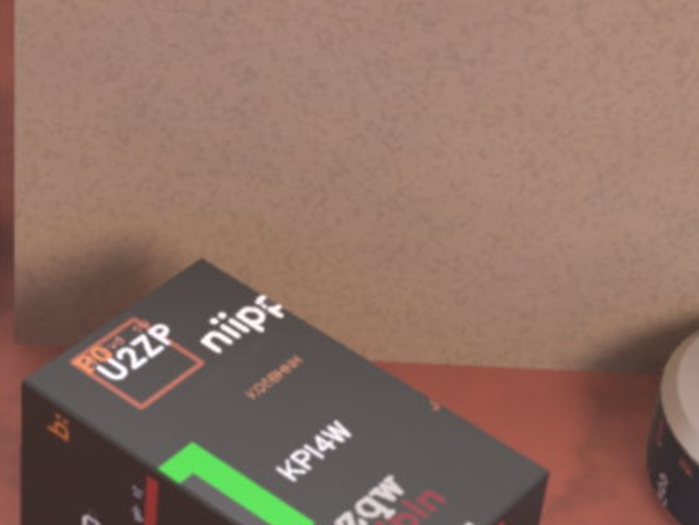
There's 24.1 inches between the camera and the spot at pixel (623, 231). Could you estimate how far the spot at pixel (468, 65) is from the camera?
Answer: ~22.7 inches
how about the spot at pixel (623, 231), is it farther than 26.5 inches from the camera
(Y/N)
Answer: N
